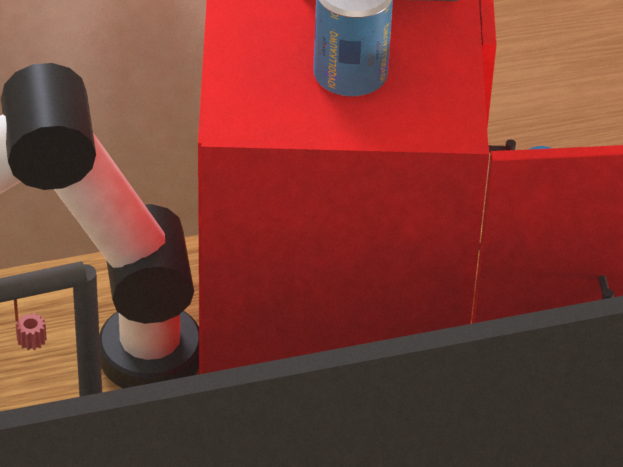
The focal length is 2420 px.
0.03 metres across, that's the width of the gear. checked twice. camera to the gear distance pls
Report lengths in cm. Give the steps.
True span = 3.0 cm (your figure)
Endpoints: (16, 332), (45, 330)
Span in pixels = sqrt((45 - 16)^2 + (332 - 330)^2) = 29 px
Depth = focal length * true span / span in pixels = 2420 * 3.0 / 29 = 250.3 cm
